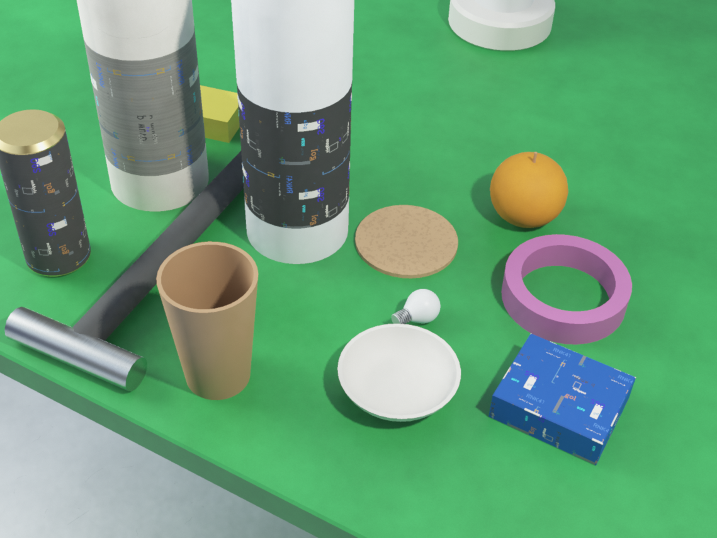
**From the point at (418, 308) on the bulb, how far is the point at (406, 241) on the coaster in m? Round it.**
0.1 metres

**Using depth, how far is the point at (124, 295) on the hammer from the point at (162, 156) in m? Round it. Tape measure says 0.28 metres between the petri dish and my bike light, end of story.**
0.13 metres

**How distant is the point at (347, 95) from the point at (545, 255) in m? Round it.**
0.22 metres

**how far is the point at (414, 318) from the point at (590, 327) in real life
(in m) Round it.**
0.14 metres

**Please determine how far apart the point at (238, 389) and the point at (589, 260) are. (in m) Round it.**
0.31 metres

